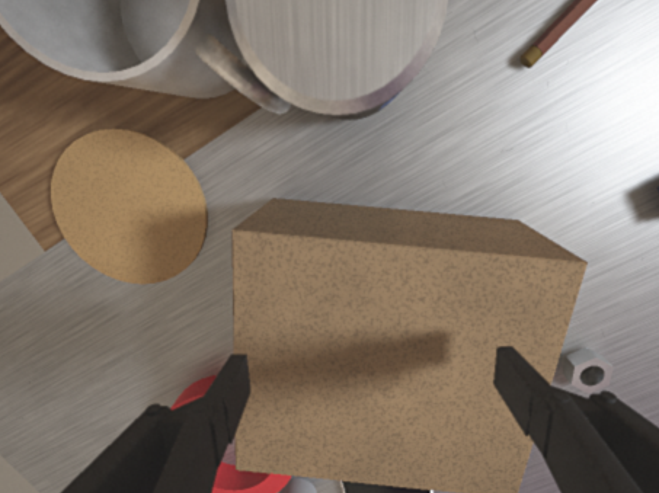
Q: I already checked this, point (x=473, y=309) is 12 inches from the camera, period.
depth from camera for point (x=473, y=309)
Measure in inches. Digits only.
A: 12
